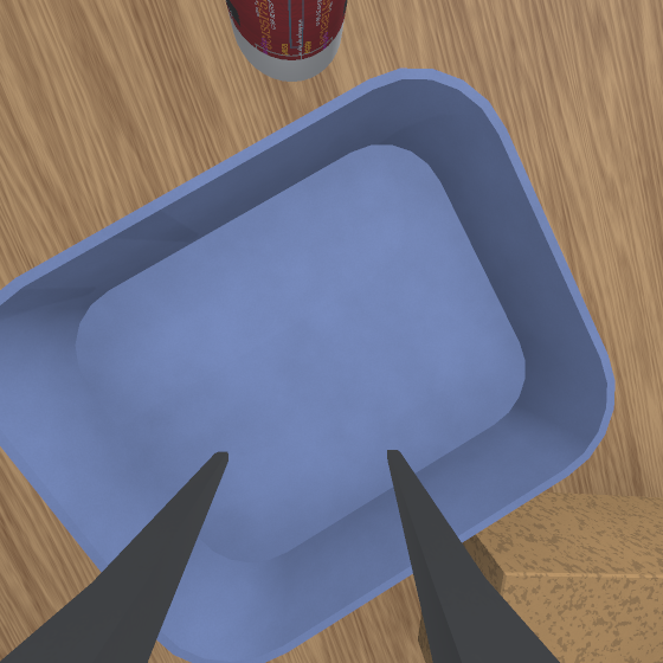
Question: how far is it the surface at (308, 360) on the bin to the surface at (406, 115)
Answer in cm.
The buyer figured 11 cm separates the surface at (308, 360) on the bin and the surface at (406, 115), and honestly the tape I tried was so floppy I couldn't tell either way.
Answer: 12.5 cm

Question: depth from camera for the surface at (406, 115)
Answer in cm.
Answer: 14.1 cm

